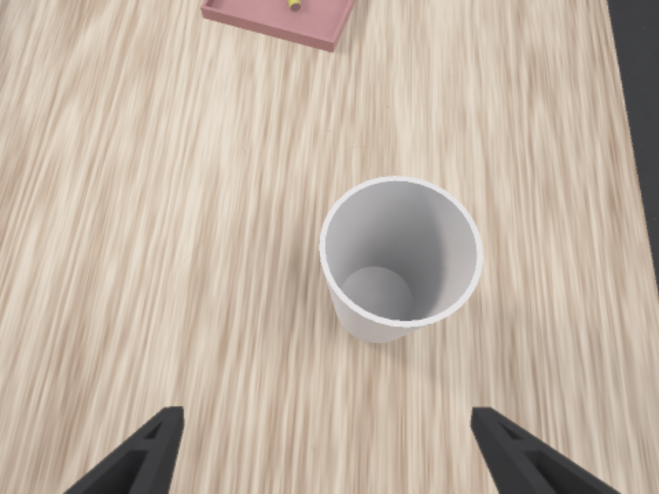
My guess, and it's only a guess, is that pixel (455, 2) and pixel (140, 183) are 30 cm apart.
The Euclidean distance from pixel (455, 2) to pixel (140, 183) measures 33 cm.
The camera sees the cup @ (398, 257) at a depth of 36 cm.
